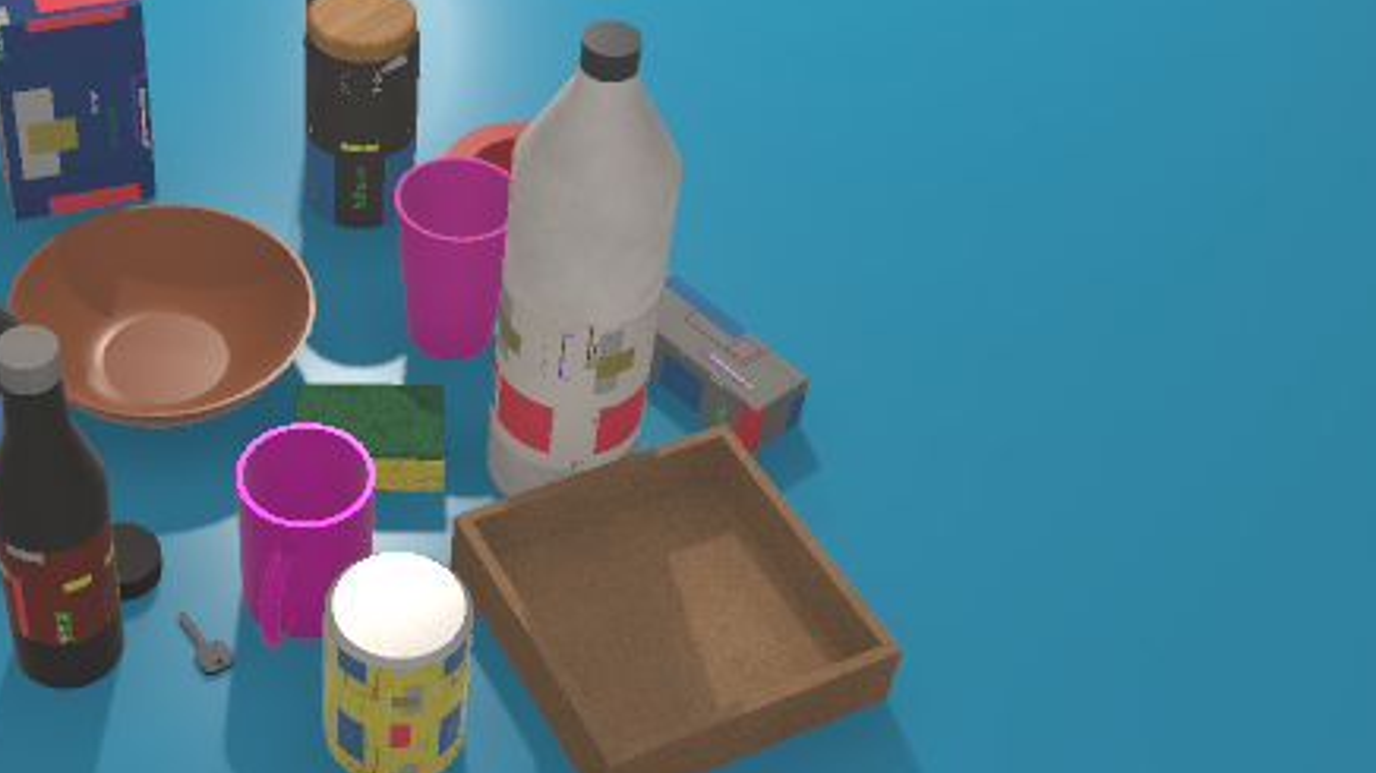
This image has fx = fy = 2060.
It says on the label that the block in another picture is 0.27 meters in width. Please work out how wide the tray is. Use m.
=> 0.18 meters or so.
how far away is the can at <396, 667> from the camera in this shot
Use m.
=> I'd say 1 meter.
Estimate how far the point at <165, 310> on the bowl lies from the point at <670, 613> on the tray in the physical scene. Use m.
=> It's about 0.38 meters.
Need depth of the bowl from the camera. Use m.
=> I'd say 1.31 meters.
